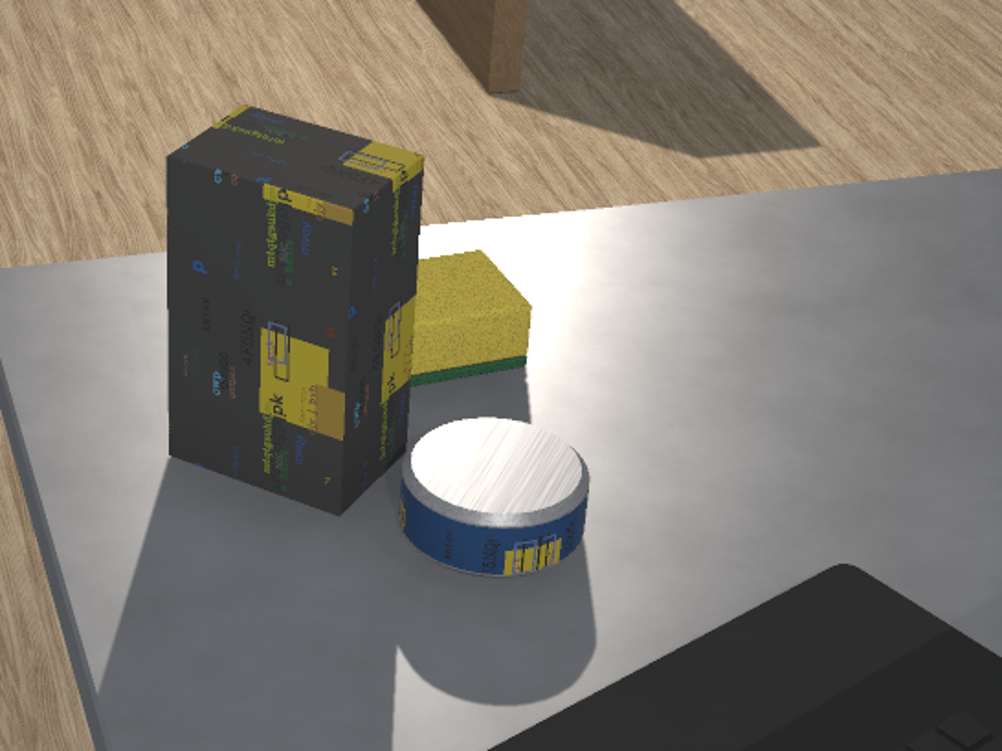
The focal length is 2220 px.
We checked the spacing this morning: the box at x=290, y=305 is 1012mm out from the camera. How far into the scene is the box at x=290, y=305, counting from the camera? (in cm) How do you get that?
Depth = 101.2 cm, as given
There's nothing to calculate: the depth is 101.2 cm.
